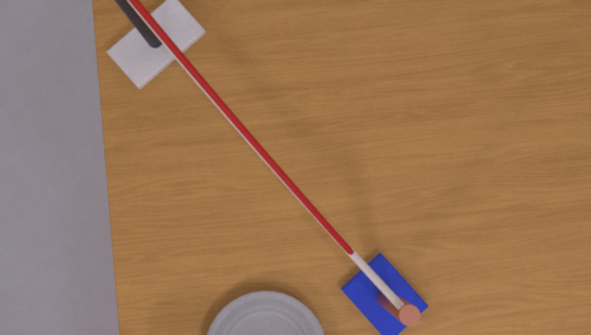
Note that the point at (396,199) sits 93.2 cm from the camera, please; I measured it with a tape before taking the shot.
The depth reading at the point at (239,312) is 90.4 cm.
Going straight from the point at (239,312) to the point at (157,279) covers 12.2 cm.
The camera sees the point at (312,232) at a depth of 92.7 cm.
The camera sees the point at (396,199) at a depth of 93.2 cm.
